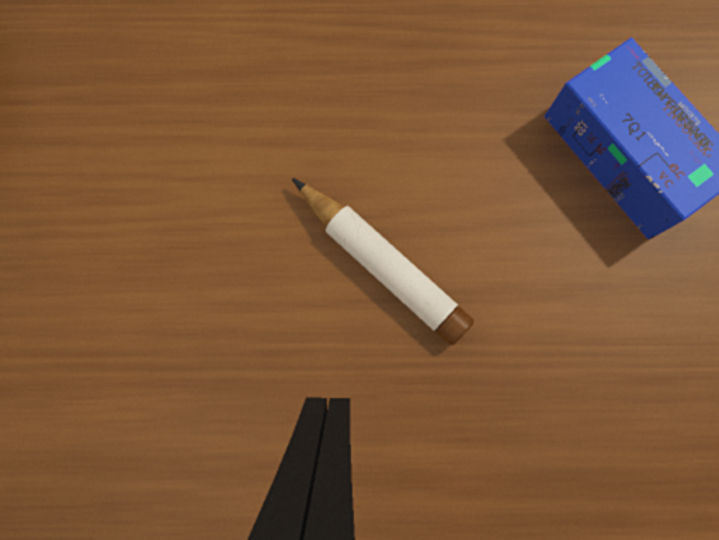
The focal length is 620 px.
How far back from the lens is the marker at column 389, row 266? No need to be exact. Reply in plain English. In camera coordinates, the marker at column 389, row 266 has a depth of 26 cm.
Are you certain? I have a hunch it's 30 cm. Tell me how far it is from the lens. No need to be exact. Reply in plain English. The camera sees the marker at column 389, row 266 at a depth of 26 cm.
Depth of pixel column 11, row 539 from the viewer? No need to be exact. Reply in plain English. Seen from the camera, pixel column 11, row 539 lies at a depth of 25 cm.
